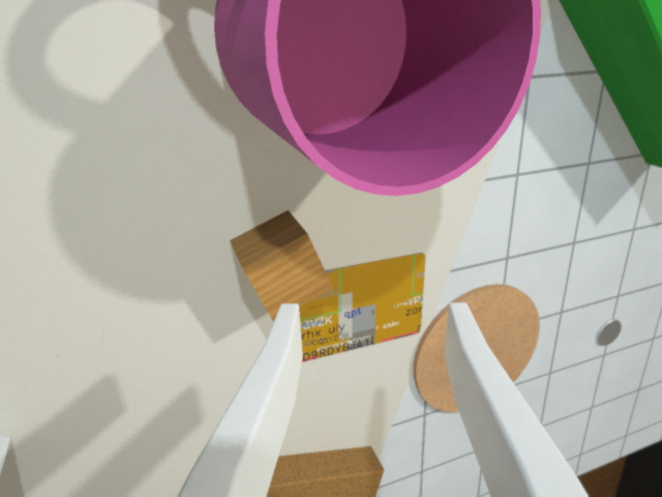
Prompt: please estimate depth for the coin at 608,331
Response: I'd say 36.7 cm.

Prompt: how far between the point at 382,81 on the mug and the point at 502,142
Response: About 8.3 cm, straight-line.

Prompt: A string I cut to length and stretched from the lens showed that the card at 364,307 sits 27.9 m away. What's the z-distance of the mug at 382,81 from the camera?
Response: The camera is 22.7 cm from the mug at 382,81.

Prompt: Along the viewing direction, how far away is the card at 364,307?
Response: It looks closer to 27.9 cm, so I'd double-check that 27.9 m.

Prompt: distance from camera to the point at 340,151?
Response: The point at 340,151 sits about 19.7 cm away.

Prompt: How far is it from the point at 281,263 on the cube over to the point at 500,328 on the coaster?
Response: 17.3 cm or so.

